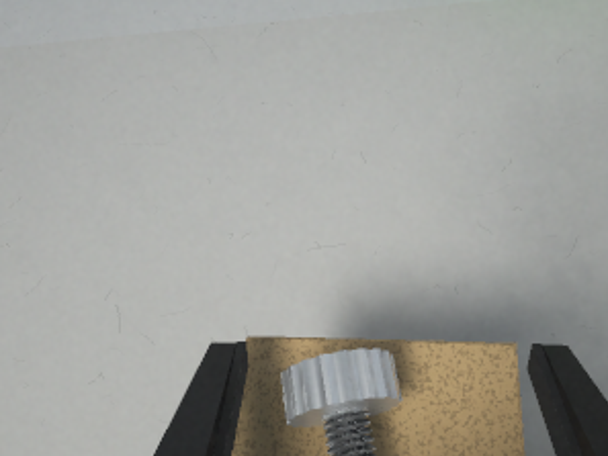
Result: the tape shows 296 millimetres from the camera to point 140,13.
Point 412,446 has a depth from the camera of 119 millimetres.
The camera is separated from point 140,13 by 296 millimetres.
